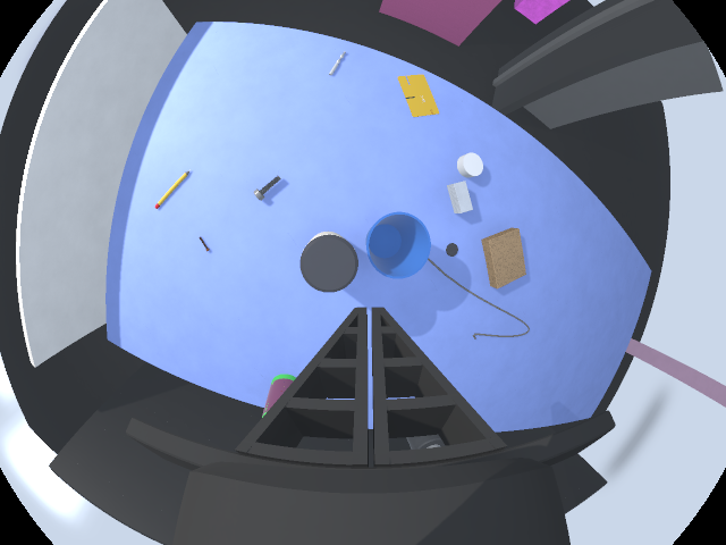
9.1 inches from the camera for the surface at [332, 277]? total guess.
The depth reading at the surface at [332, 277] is 11.2 inches.
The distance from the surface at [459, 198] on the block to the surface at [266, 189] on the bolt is 12.1 inches.
